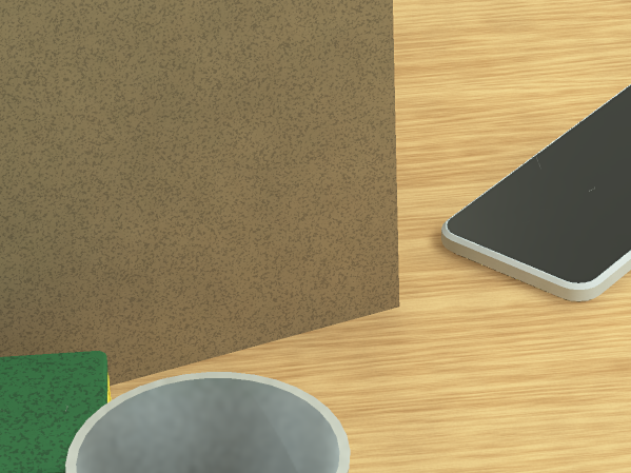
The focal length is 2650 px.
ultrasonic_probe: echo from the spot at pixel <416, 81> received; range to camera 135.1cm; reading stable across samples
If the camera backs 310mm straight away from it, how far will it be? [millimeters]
1661mm.

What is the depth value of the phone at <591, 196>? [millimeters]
1239mm.

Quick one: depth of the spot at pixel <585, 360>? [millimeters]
1151mm.

